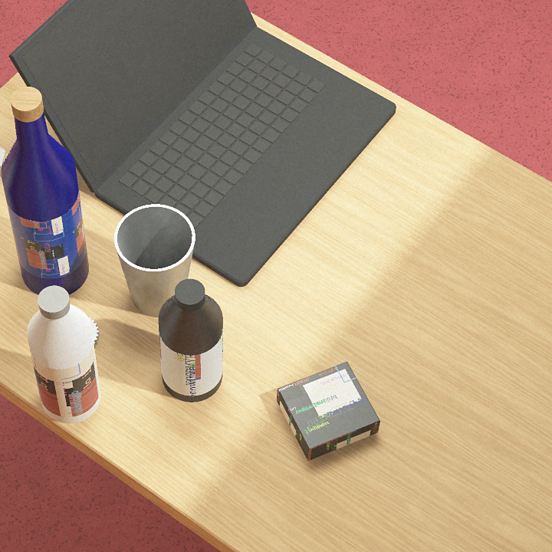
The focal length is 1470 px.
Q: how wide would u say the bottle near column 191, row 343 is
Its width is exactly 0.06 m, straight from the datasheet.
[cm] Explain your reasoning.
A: Physical span: about 6.0 cm (given)
No estimate is needed, so the answer is 6.0 cm.
